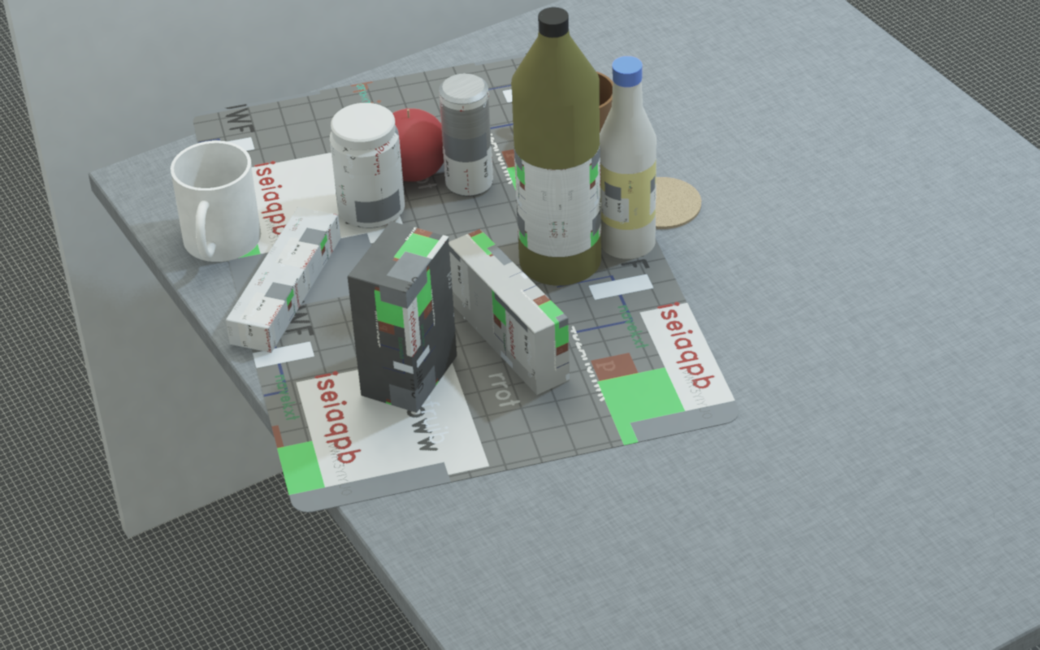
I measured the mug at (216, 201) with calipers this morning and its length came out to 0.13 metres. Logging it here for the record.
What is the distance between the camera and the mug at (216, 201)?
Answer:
About 2.35 metres
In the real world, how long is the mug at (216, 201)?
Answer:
0.13 metres
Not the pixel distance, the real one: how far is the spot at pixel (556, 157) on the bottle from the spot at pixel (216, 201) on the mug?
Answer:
About 0.38 metres
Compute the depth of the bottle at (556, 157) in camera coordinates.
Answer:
About 2.24 metres
